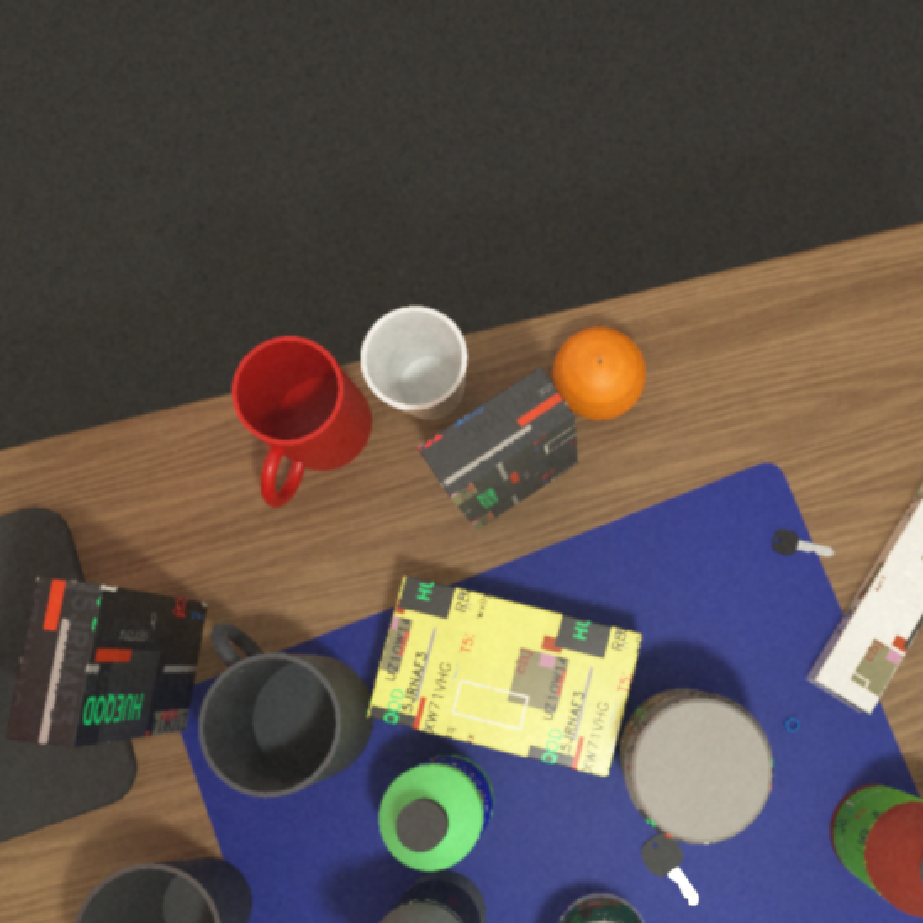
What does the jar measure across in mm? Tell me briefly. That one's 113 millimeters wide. The jar measures 113 millimeters across.
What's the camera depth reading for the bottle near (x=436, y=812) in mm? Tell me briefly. The camera is separated from the bottle near (x=436, y=812) by 905 millimeters.
